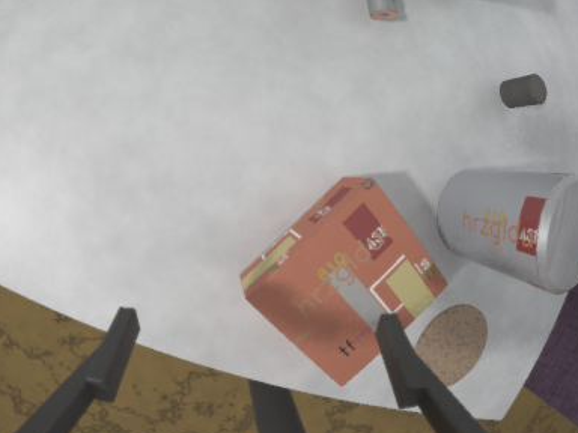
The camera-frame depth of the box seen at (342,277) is 0.2 m.
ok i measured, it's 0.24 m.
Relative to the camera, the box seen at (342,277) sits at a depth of 0.24 m.
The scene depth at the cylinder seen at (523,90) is 0.29 m.
